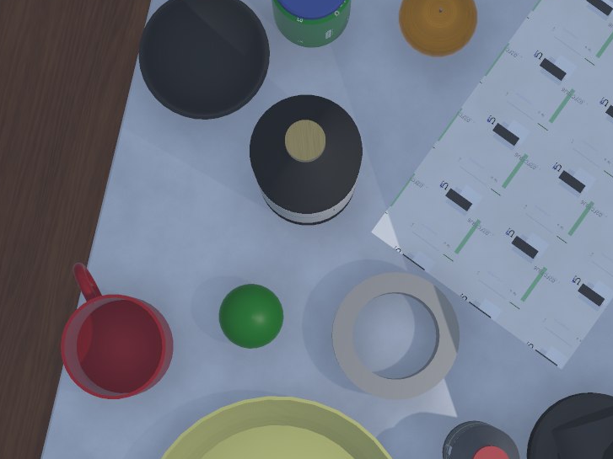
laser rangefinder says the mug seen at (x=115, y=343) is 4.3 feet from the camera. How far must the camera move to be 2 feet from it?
That would be 2.3 feet.
